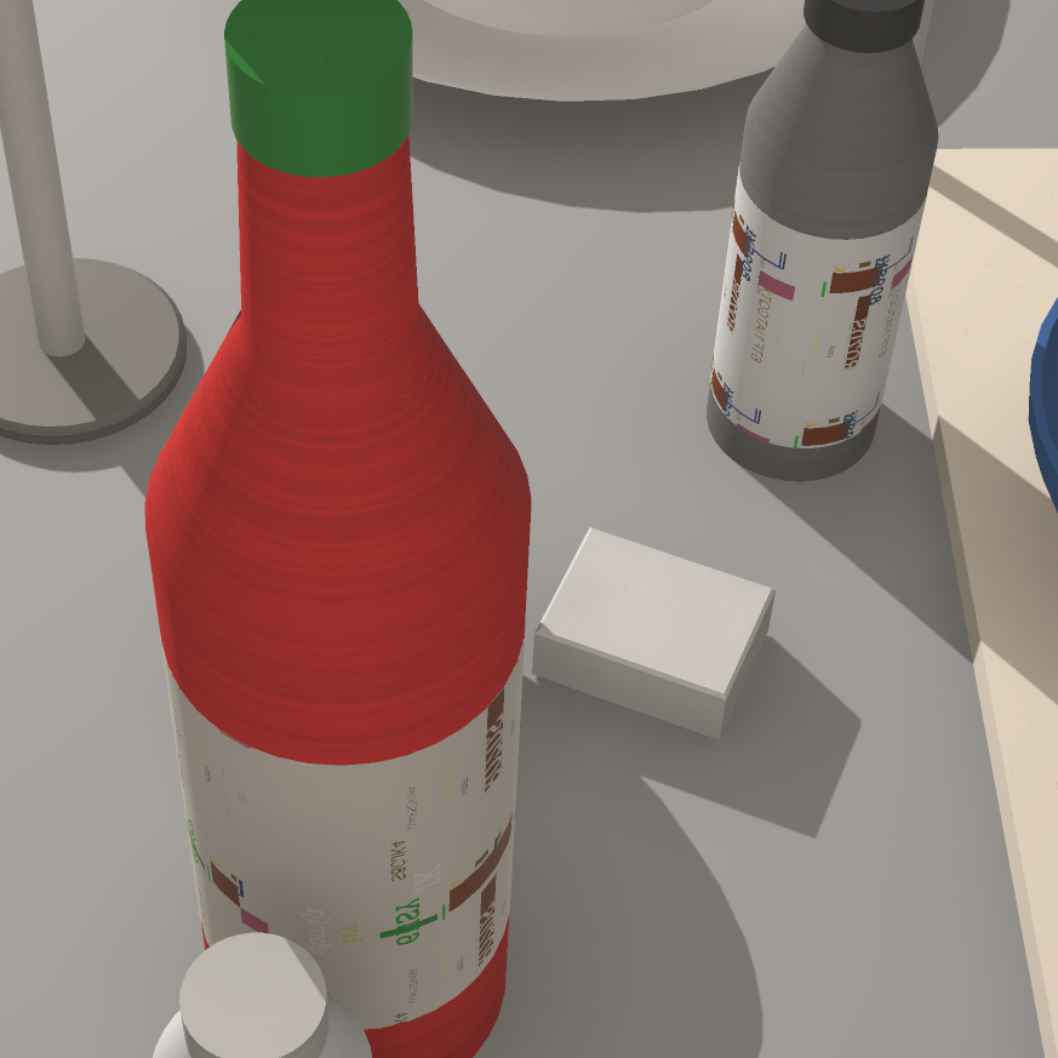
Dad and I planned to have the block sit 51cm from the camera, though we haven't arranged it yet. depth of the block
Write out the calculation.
Real size ≈ 5.7 cm
Opposite edges: (554, 596), (750, 666)
Size in pixels = √((750 - 554)² + (666 - 596)²) = 208 px
Focal length ≈ 2420 px
Depth = focal length · real size / size in pixels = 2420 · 5.7 / 208 = 66.3 cm
